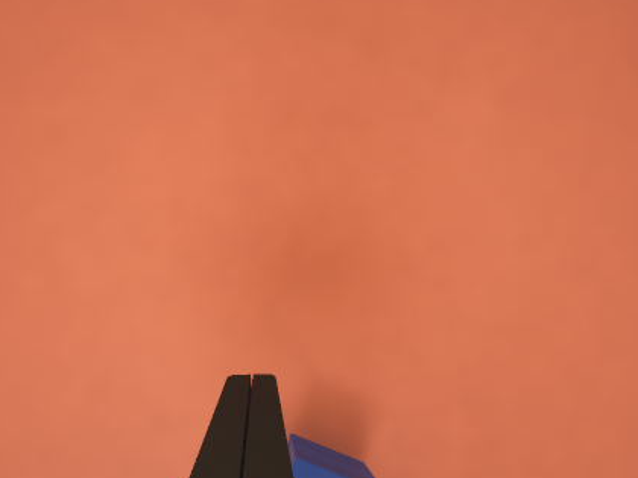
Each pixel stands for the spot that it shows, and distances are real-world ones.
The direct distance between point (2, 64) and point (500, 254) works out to 35 cm.
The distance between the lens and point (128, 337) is 19 cm.
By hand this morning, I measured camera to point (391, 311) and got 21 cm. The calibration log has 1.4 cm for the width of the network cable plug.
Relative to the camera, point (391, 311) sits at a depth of 21 cm.
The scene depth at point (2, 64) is 22 cm.
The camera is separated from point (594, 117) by 27 cm.
